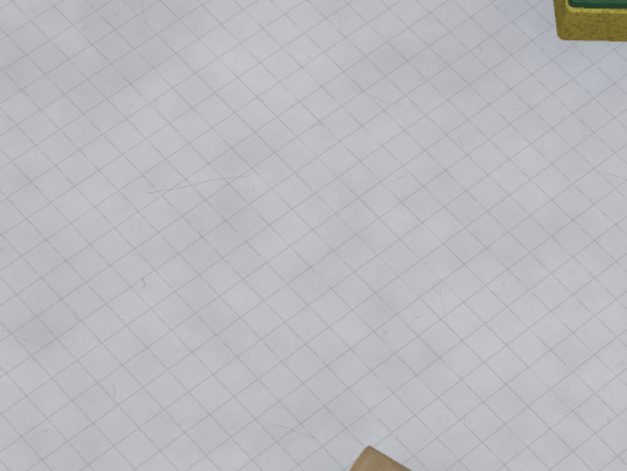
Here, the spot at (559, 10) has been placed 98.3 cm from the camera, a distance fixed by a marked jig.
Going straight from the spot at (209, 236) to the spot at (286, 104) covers 6.4 cm.
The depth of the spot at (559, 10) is 98.3 cm.
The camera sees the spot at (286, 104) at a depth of 95.8 cm.
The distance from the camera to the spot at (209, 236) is 92.5 cm.
